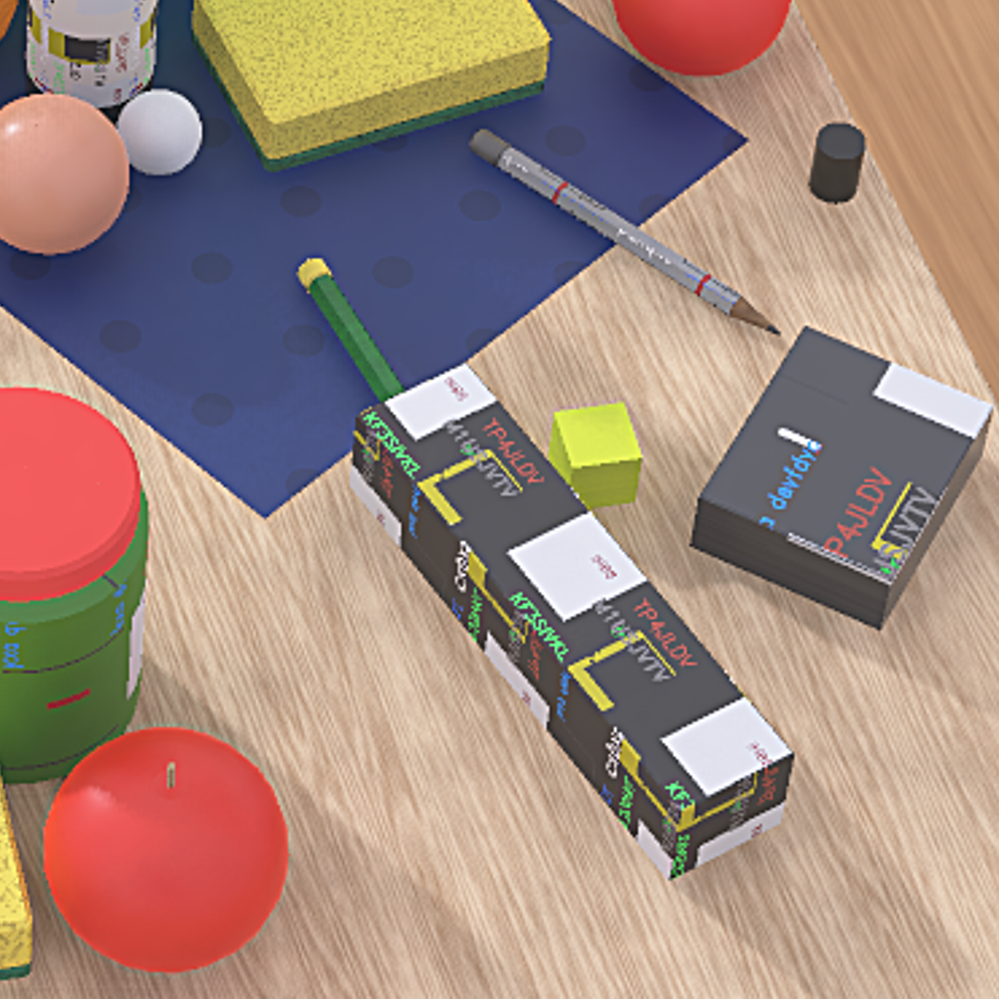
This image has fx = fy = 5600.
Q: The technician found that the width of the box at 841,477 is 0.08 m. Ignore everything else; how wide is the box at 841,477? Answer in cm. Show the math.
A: Real span = 8.0 cm (given)
There's nothing to calculate: the width is 8.0 cm.
